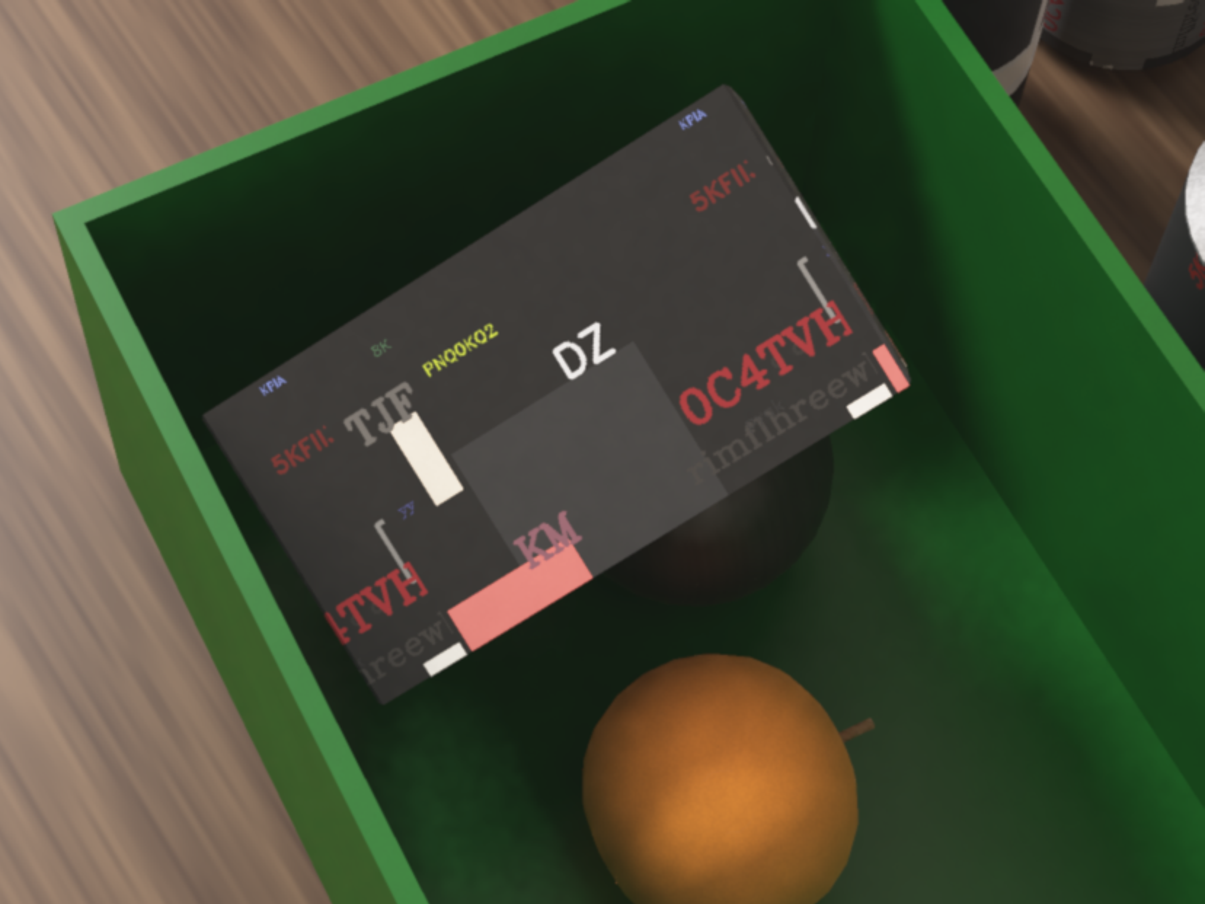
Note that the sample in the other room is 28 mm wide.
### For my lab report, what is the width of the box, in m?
0.071

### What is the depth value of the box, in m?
0.558

